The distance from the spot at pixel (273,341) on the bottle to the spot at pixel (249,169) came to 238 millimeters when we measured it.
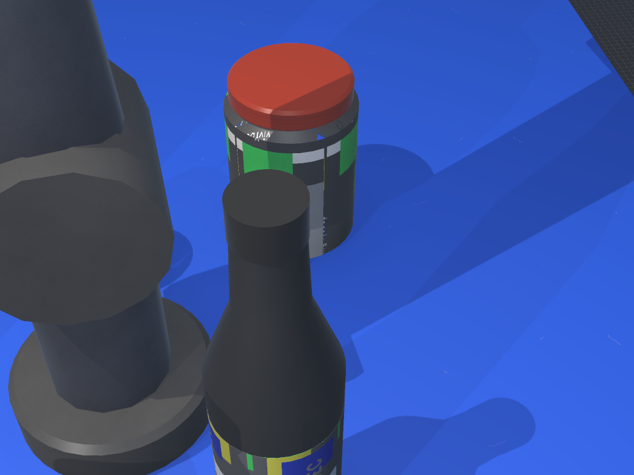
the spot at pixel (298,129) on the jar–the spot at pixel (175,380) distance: 164 millimeters
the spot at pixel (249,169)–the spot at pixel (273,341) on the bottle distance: 238 millimeters
